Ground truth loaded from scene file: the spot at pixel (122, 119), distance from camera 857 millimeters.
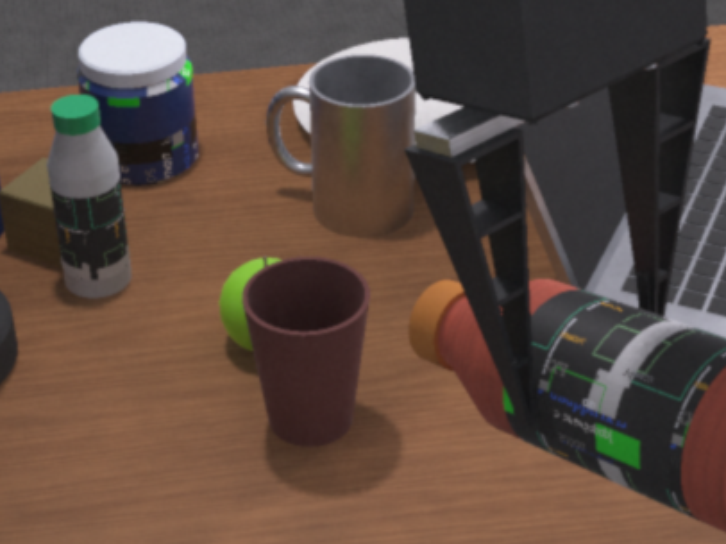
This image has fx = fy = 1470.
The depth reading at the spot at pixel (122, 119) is 857 millimeters.
